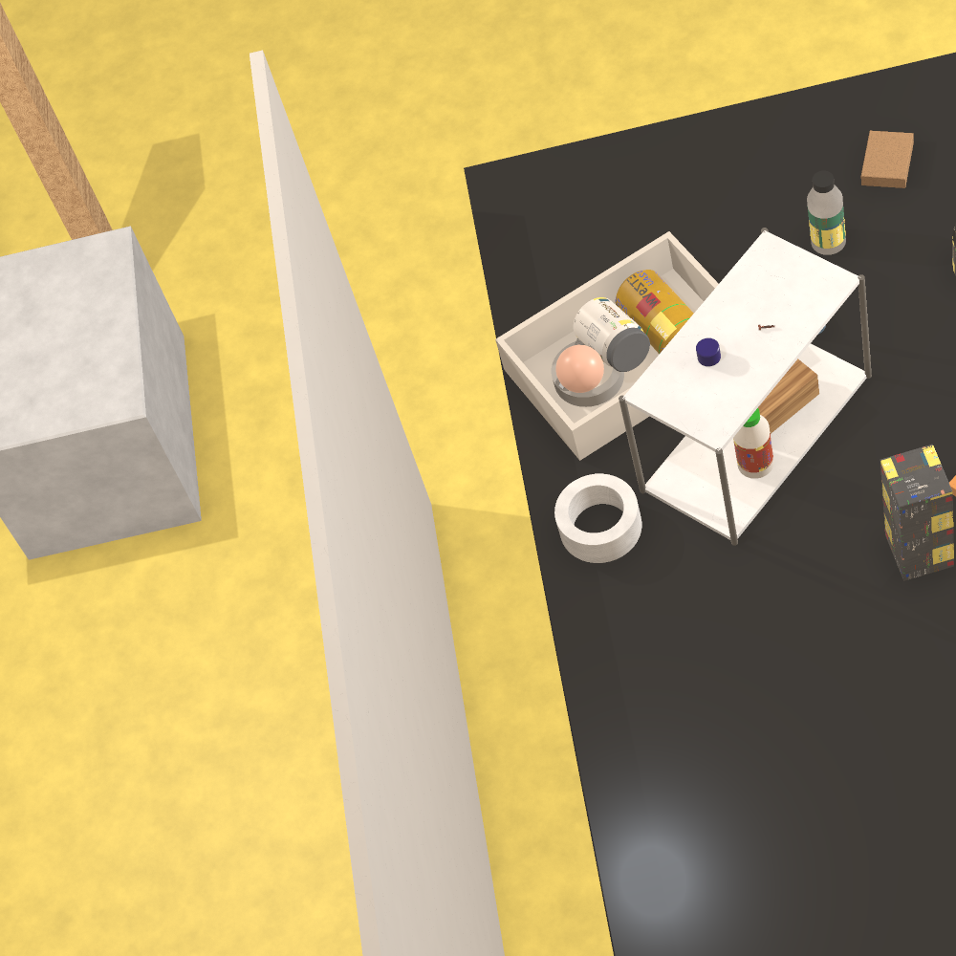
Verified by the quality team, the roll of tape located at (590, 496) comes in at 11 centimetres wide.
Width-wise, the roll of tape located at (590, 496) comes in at 11 centimetres.
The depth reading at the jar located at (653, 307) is 330 centimetres.
